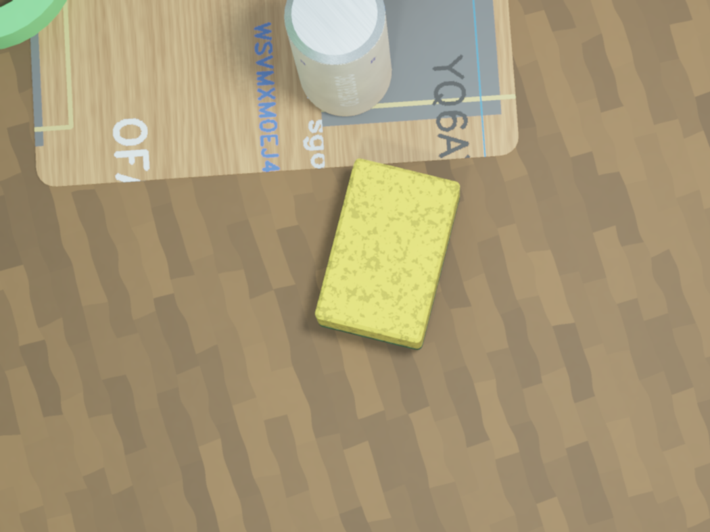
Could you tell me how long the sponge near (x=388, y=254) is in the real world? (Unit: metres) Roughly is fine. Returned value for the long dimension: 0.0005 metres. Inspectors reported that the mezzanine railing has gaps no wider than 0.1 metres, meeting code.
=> That 0.0005 metres doesn't fit this picture. I'd estimate 0.1 metres.
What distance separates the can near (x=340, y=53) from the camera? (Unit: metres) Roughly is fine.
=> 1.3 metres
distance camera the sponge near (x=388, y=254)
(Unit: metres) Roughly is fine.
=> 1.4 metres
